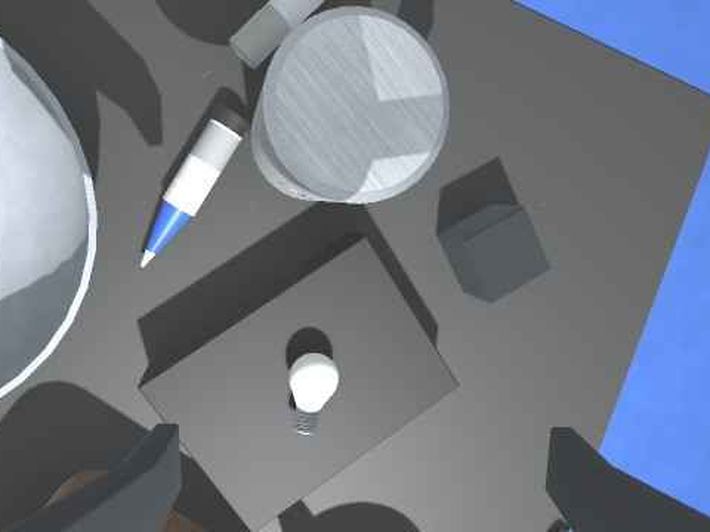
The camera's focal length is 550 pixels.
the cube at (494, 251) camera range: 29.4 cm
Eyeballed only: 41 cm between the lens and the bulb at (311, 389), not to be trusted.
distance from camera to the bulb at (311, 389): 25.7 cm
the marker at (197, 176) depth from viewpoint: 27.6 cm
